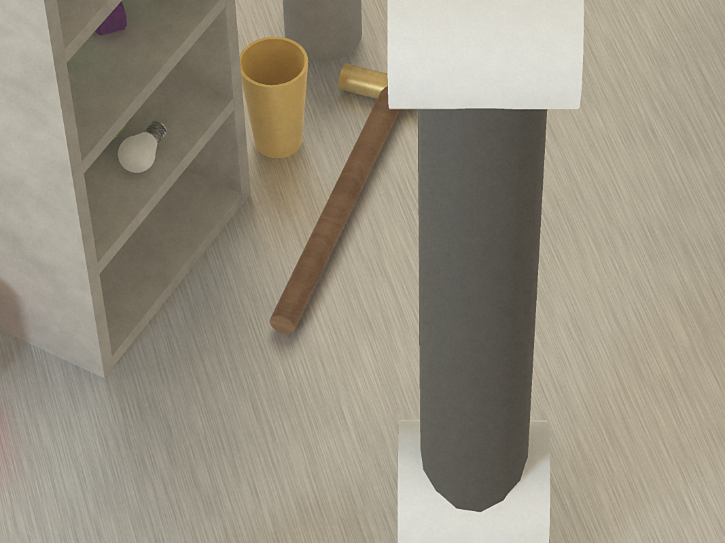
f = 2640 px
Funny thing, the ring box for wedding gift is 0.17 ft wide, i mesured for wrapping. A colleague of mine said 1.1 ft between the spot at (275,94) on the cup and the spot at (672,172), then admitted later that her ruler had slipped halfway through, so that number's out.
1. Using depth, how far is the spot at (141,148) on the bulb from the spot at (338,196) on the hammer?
0.8 ft.
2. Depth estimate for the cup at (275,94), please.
8.1 ft.
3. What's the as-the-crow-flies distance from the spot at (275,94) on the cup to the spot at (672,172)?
1.3 ft.
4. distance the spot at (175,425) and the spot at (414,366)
0.7 ft.
